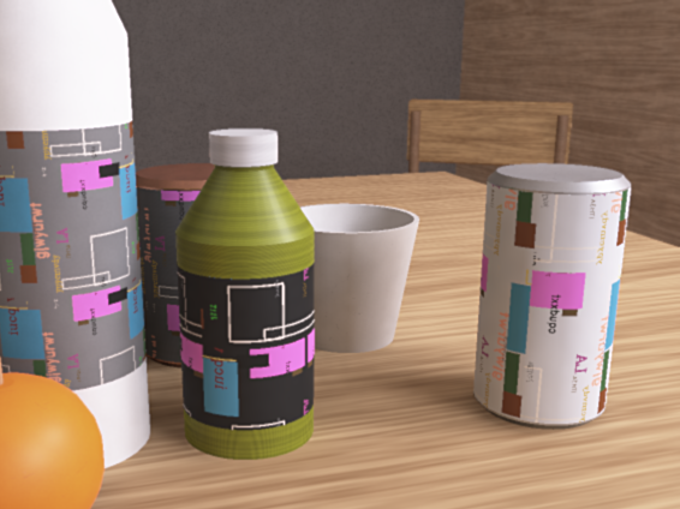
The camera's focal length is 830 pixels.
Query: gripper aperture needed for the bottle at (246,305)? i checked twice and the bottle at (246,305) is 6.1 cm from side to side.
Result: 6.1 cm wide.
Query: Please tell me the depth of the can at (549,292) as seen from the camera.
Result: The camera is 38.1 cm from the can at (549,292).
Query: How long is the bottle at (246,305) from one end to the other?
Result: 14.8 cm.
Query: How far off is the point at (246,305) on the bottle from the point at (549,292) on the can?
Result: I get 14.1 cm.
